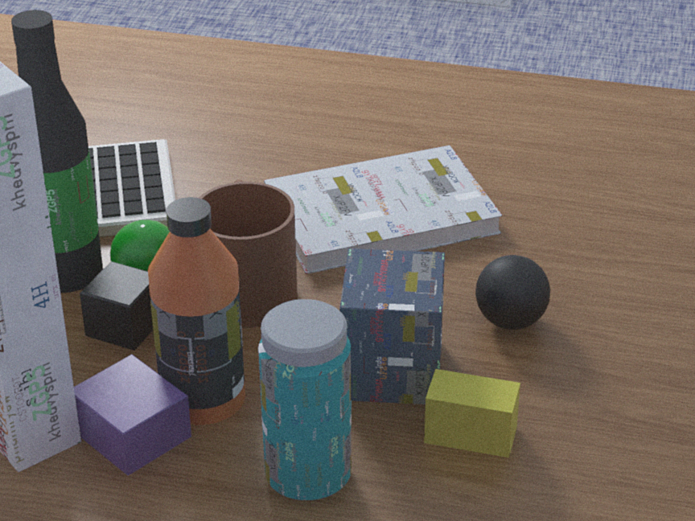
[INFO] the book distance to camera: 1.314m
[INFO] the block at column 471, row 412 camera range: 1.074m
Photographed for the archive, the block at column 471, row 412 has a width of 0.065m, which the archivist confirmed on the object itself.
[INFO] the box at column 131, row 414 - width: 0.075m
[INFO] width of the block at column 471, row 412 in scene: 0.065m
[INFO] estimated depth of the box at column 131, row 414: 1.071m
